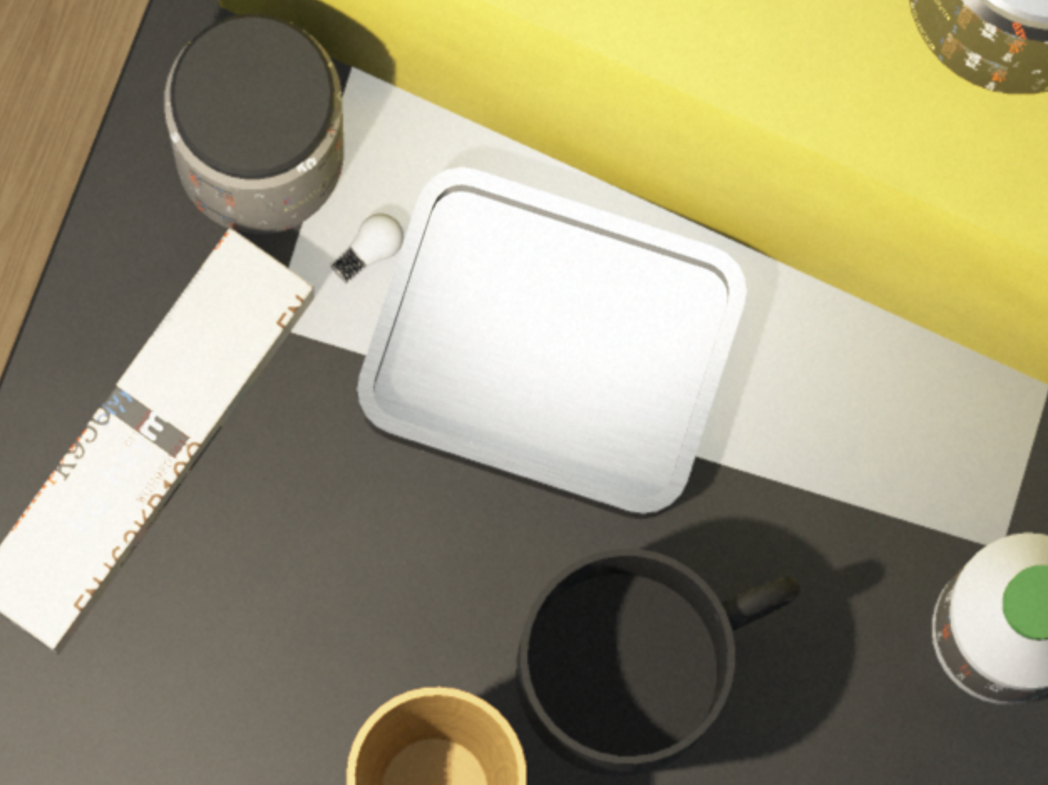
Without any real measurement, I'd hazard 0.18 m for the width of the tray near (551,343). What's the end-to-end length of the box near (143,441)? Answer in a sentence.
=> Along its longest axis, the box near (143,441) measures 0.19 m.
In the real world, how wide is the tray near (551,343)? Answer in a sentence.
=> Edge to edge, the tray near (551,343) spans 0.15 m.
